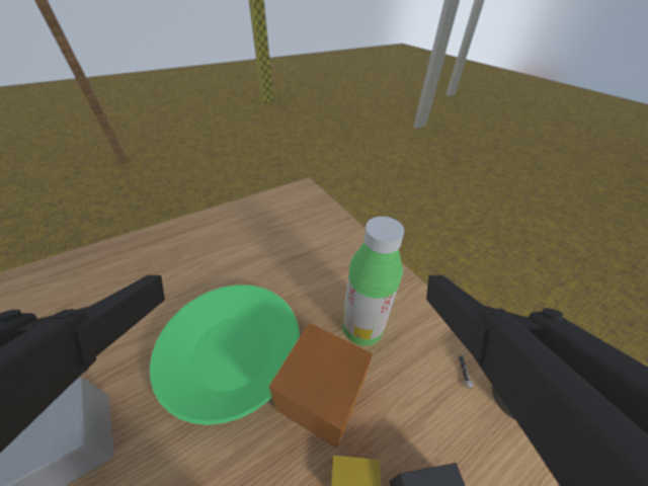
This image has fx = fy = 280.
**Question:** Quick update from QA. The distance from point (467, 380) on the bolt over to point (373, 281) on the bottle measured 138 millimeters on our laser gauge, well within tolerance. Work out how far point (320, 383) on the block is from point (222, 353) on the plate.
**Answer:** 116 millimeters.

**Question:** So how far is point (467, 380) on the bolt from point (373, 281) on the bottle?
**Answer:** 138 millimeters.

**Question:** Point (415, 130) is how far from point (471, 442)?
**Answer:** 2205 millimeters.

